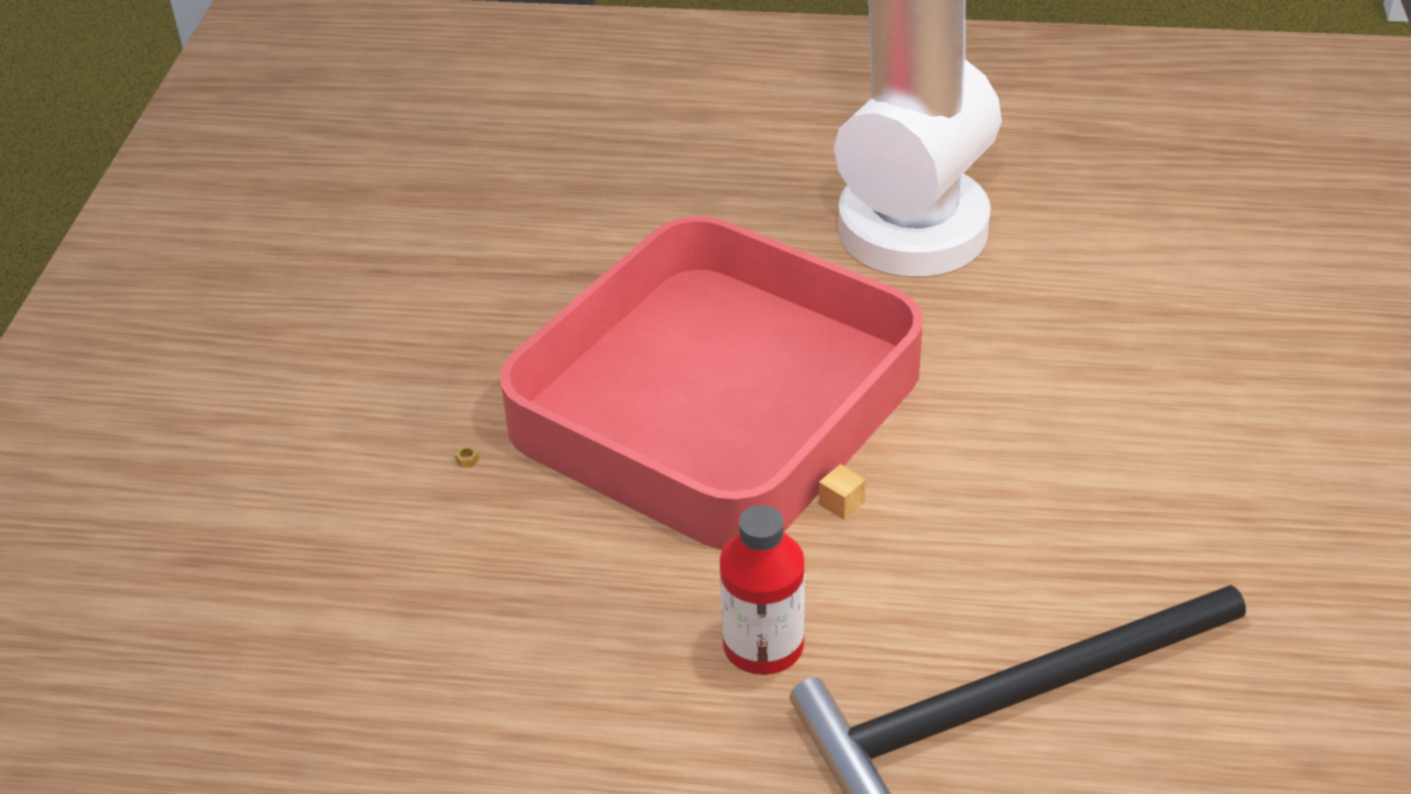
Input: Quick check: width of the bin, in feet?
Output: 0.9
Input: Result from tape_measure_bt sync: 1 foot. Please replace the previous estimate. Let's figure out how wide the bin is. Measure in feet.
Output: 1
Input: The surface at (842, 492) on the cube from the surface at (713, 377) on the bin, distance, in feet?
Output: 0.7
